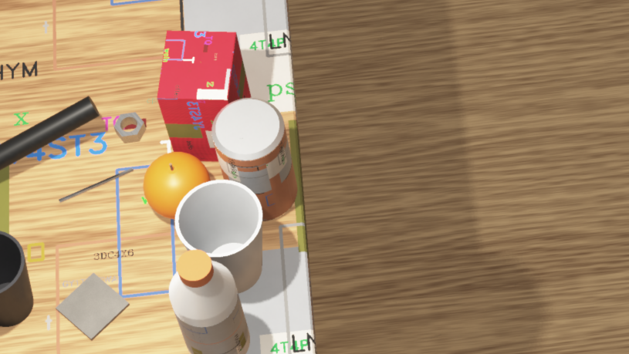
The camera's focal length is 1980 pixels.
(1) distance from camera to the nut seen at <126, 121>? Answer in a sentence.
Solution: I'd estimate 1.94 metres.
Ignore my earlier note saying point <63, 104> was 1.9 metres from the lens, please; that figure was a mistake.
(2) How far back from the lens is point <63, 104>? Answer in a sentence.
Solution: The camera is 1.96 metres from point <63, 104>.
